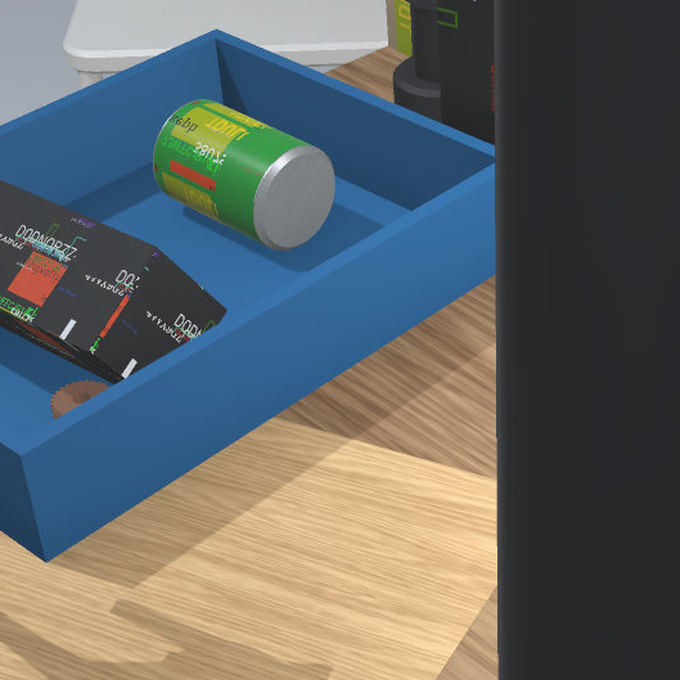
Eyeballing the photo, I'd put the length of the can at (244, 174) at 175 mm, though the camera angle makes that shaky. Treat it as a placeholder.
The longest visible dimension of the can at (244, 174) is 126 mm.
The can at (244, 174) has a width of 71 mm.
